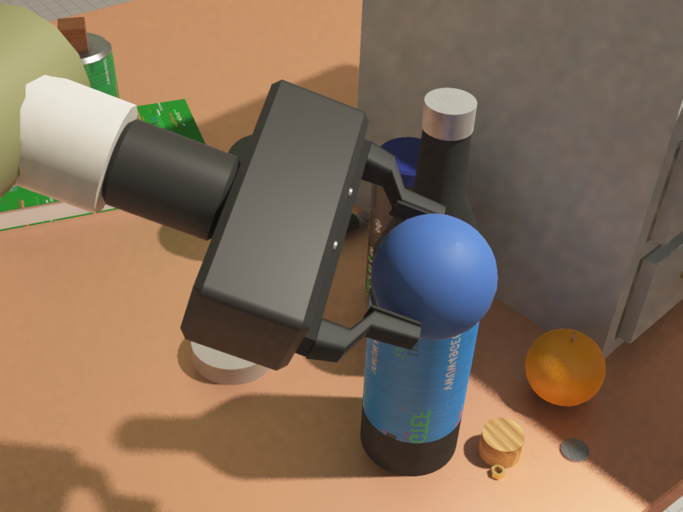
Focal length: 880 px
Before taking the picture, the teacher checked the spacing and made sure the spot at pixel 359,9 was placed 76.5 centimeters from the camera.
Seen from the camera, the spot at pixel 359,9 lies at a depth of 76.5 centimeters.
